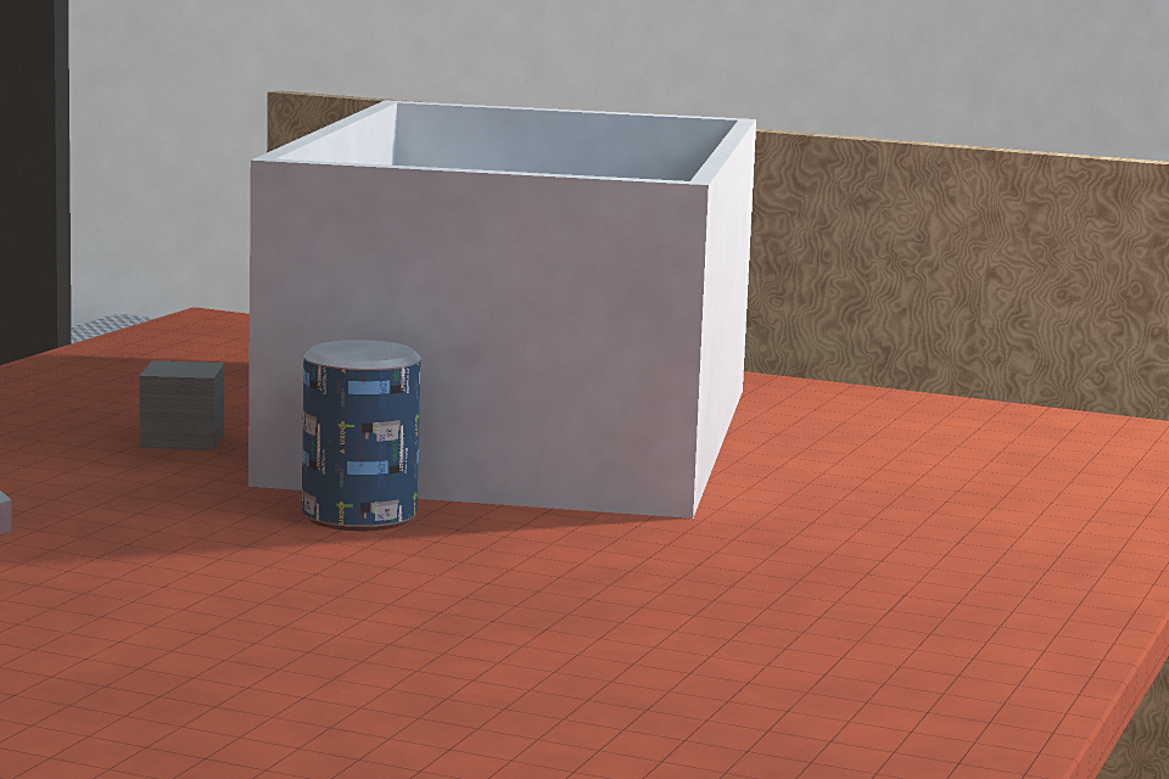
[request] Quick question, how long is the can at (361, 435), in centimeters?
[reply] 12 centimeters
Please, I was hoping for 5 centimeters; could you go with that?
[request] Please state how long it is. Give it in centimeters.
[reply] 12 centimeters
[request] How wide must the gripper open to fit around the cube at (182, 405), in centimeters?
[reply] 6 centimeters
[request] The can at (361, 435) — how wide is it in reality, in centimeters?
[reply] 7 centimeters
